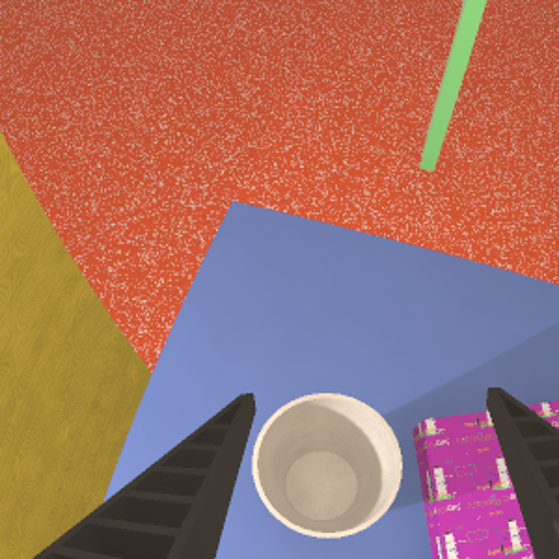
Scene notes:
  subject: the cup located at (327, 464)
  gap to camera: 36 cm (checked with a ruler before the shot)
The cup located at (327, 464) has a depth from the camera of 36 cm.
